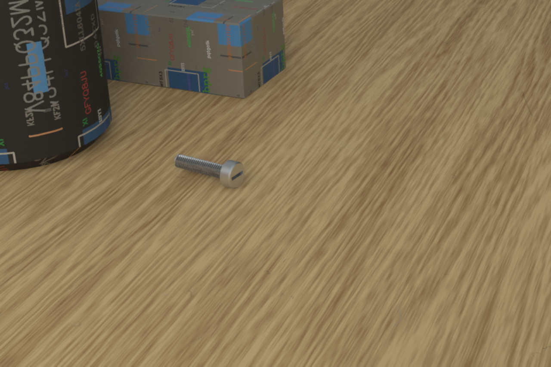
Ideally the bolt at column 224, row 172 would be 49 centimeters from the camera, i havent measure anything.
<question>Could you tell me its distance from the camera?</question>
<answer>It's about 43.7 centimeters away.</answer>
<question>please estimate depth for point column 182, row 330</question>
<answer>Point column 182, row 330 sits about 35.1 centimeters away.</answer>
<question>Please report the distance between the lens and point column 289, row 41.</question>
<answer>Around 60.9 centimeters.</answer>
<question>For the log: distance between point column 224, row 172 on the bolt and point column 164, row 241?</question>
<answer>Somewhere around 4.7 centimeters.</answer>
